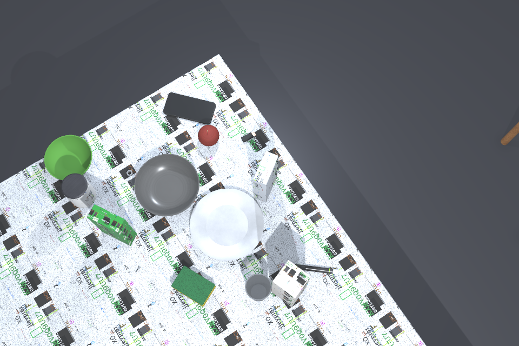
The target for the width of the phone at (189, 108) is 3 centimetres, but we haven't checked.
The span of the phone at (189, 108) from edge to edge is 7 centimetres.
